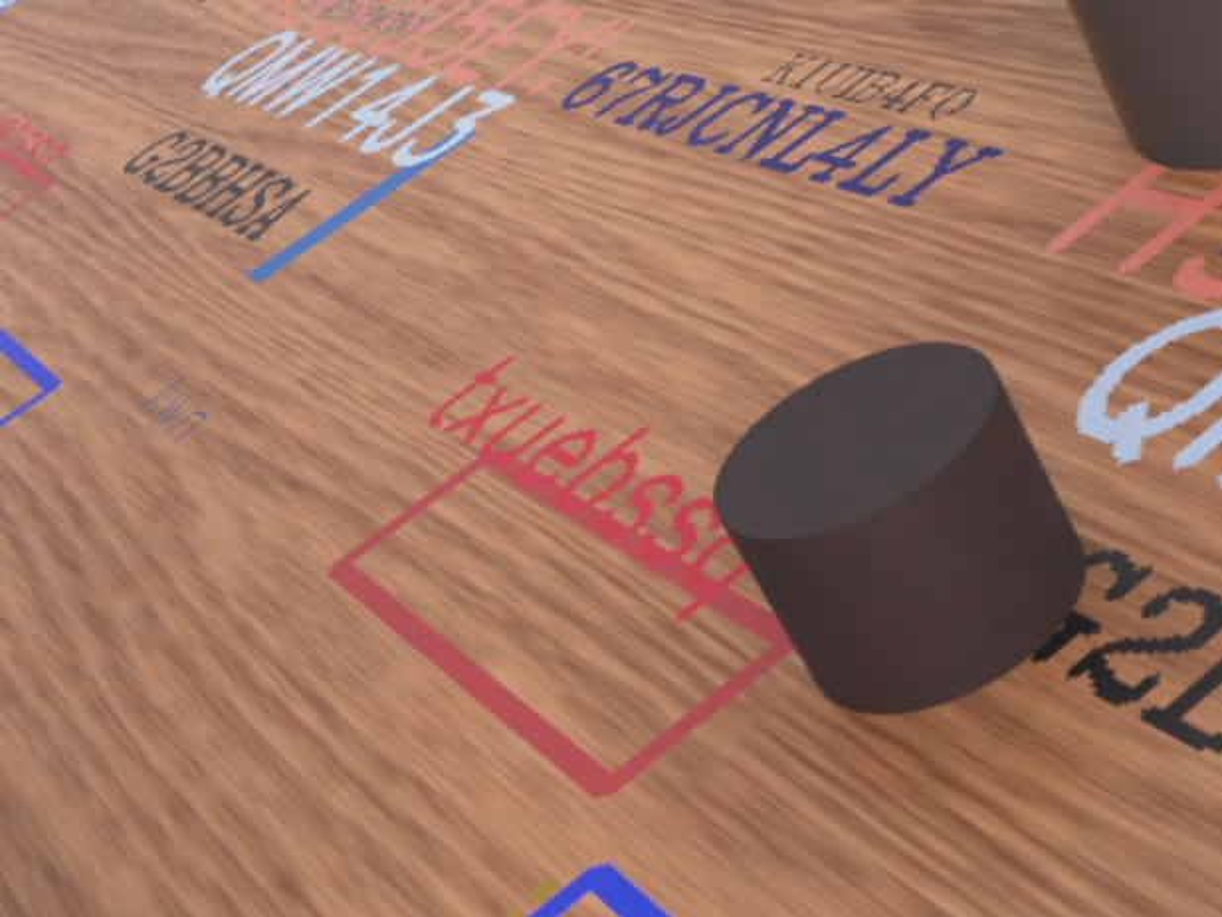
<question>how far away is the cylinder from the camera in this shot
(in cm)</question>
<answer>About 27 cm.</answer>
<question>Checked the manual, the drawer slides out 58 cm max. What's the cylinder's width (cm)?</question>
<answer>Looks like 3 cm.</answer>
